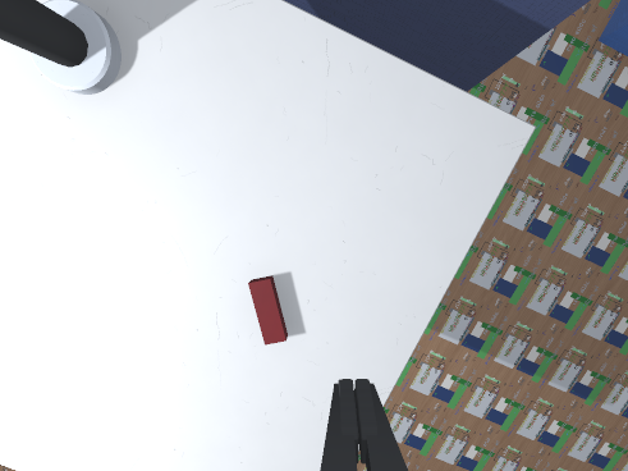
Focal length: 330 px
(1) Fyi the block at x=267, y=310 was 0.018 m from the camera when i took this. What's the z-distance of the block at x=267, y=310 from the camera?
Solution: I think there's been a mix-up: it looks like 0.411 m, not 0.018 m.
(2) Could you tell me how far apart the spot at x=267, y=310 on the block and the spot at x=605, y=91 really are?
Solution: around 1.476 m
